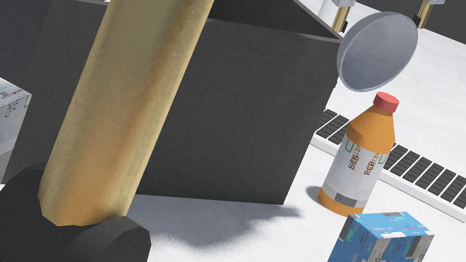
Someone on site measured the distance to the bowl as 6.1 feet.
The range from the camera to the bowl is 6.1 feet.
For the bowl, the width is 0.4 feet.
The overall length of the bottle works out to 0.6 feet.
